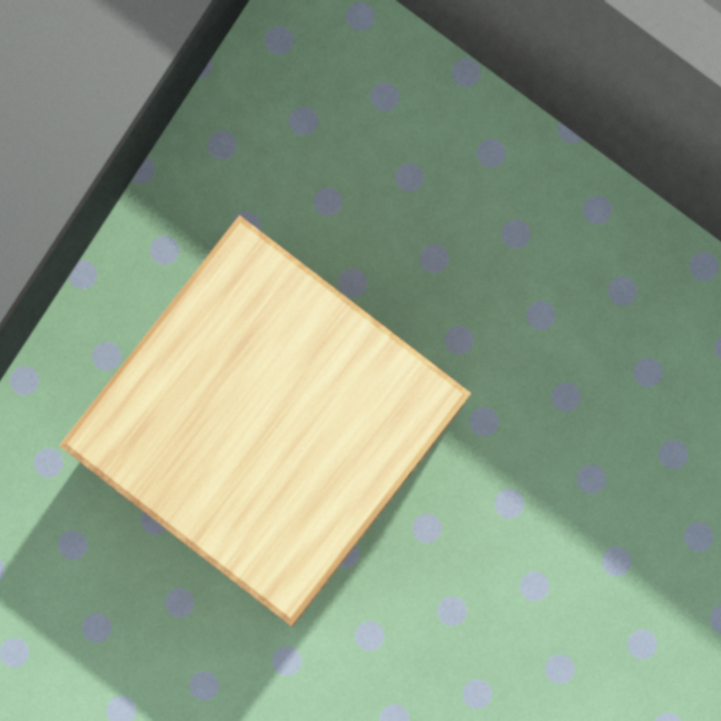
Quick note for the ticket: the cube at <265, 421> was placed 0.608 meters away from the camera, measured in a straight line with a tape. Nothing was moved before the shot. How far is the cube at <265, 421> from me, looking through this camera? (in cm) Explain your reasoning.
Distance from the camera: about 60.8 cm (as stated)
No estimate is needed, so the answer is 60.8 cm.
